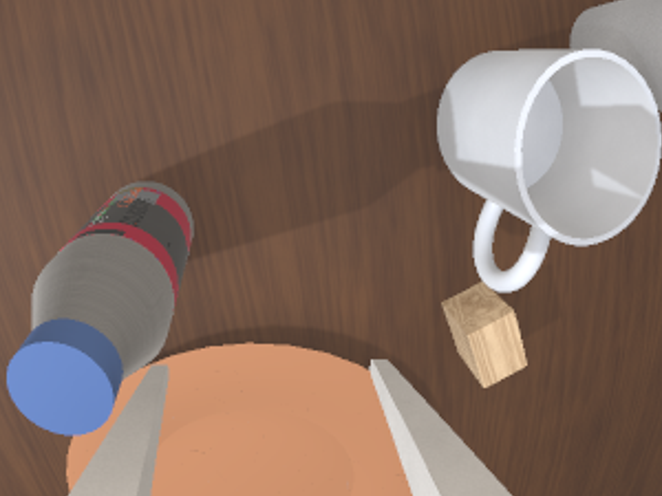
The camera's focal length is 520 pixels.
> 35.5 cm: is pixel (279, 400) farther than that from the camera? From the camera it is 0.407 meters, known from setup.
Yep
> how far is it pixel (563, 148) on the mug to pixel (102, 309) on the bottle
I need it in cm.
34.7
